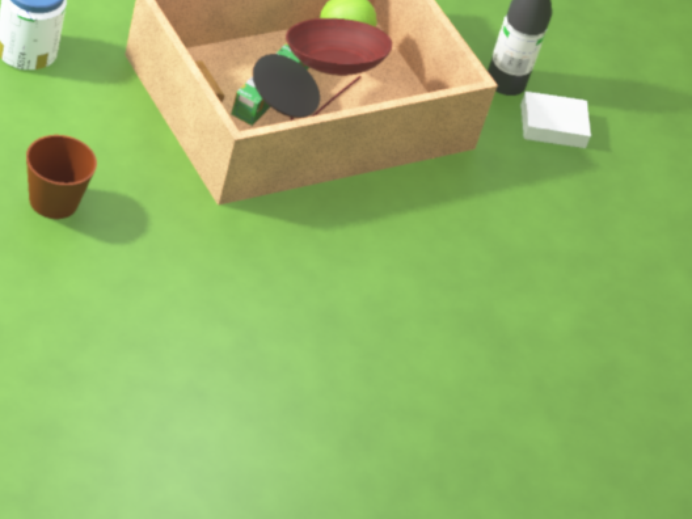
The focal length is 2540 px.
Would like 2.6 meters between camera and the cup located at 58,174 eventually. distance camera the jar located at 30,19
It's 3.35 meters away.
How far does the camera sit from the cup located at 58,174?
Close to 3.27 meters.
